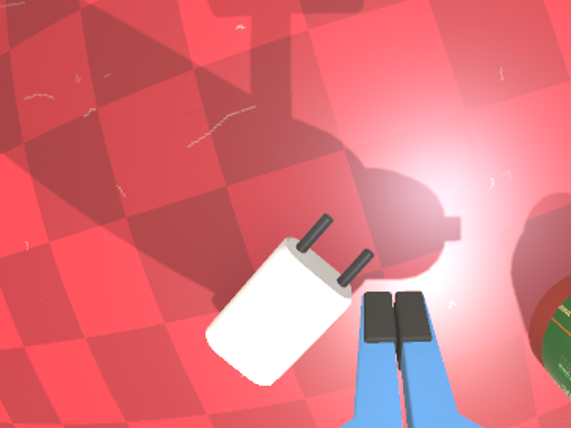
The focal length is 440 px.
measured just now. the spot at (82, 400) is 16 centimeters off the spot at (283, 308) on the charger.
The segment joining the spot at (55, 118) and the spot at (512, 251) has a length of 23.5 centimeters.
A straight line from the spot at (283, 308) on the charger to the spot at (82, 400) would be 16 centimeters long.
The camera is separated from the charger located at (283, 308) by 16.7 centimeters.
